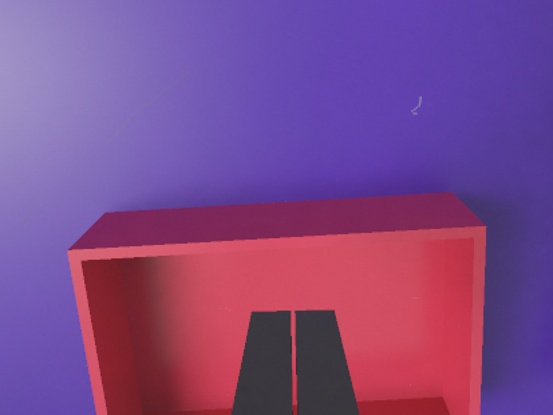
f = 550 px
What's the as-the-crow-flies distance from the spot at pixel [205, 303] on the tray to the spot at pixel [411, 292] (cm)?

6.2

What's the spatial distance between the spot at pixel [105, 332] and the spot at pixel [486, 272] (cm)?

11.2

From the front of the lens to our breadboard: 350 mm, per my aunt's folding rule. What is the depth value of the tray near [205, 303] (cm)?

16.7

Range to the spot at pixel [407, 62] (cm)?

14.6

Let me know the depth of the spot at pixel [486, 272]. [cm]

16.5

